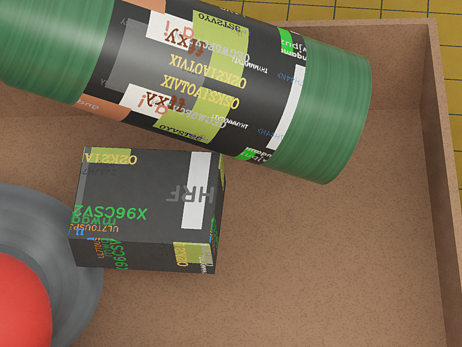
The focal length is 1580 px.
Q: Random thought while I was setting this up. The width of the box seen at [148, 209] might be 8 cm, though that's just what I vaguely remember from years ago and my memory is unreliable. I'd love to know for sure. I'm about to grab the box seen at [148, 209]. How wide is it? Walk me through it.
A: Distance ≈ 87.7 cm
Endpoints: (74, 205), (221, 213)
Apparent span = √((221 − 74)² + (213 − 205)²) = 147 px
True span = distance × apparent span / focal length = 87.7 × 147 / 1580 = 8.2 cm
